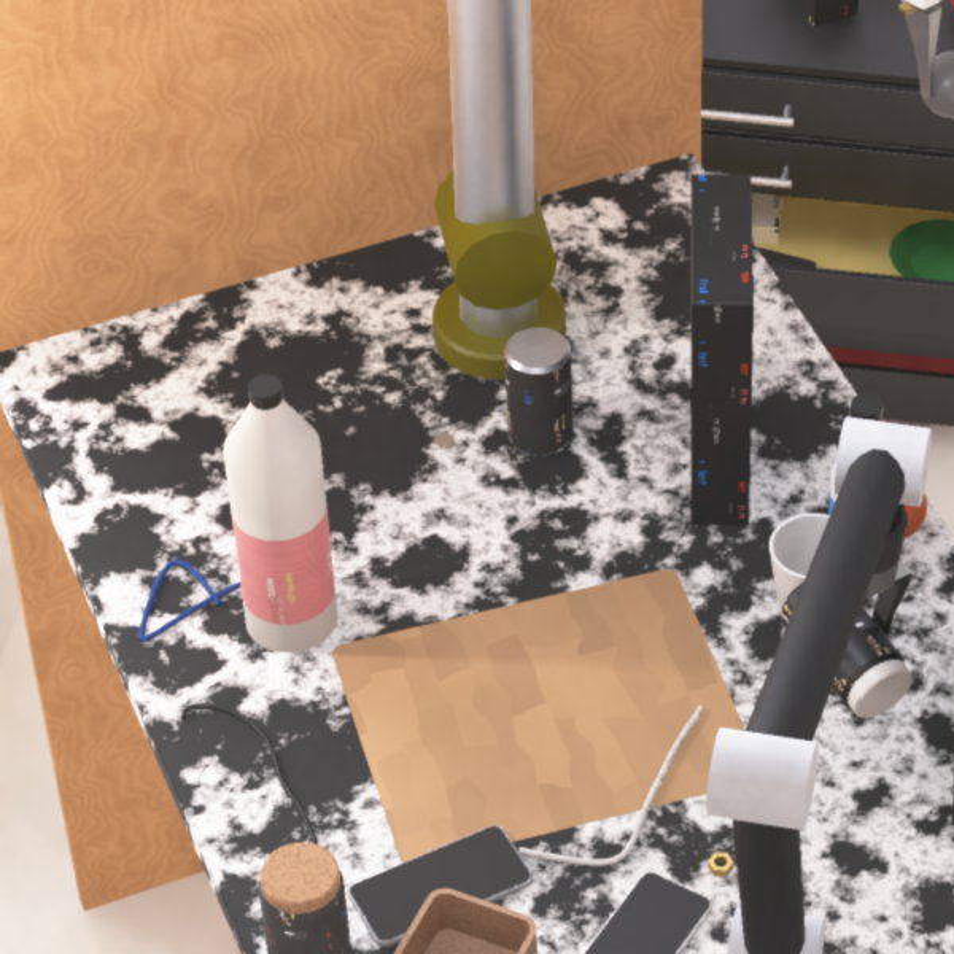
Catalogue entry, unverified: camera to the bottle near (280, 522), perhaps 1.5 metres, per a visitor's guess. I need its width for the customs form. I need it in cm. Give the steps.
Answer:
Distance ≈ 324.5 cm
Opposite edges: (232, 518), (326, 508)
Size in the image = √((326 − 232)² + (518 − 508)²) = 95 px
Focal length ≈ 3530 px
Physical size = distance × size in the image ÷ focal length = 324.5 × 95 ÷ 3530 = 8.7 cm
